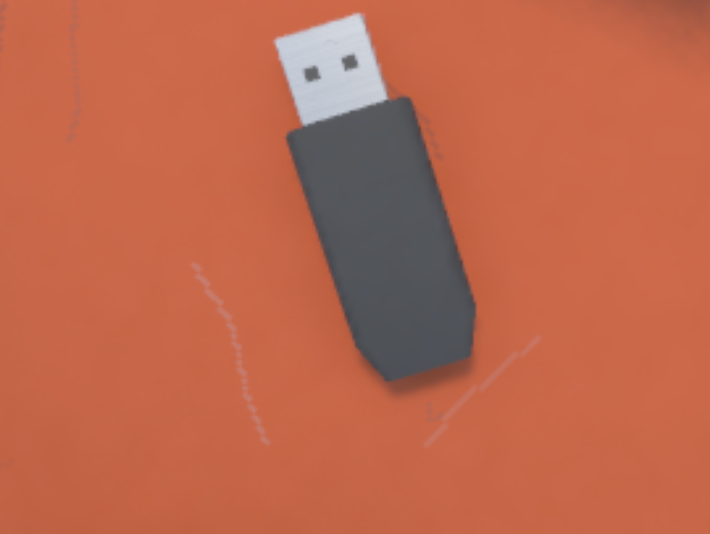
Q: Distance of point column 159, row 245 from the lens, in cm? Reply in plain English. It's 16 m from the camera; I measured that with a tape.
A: 16 m can't be right. It looks like about 16.1 cm.
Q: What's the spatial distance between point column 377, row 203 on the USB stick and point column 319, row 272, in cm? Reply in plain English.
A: Straight line: 1.6 cm.
